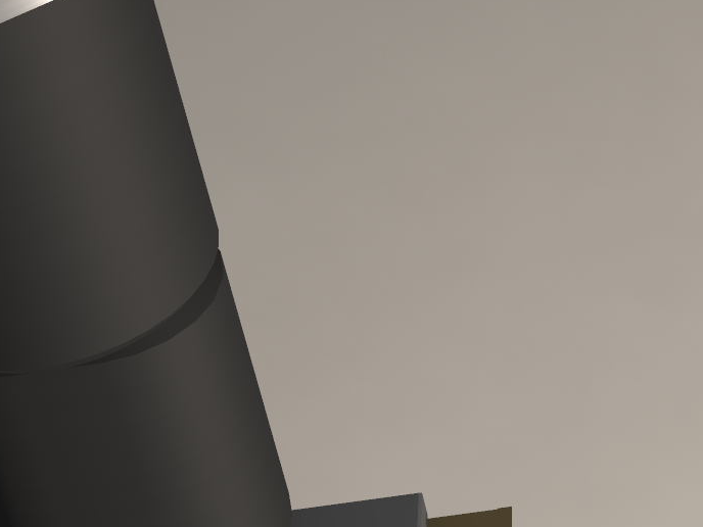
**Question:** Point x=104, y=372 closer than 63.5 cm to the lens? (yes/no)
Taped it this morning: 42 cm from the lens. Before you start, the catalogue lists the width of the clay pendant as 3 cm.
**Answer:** yes

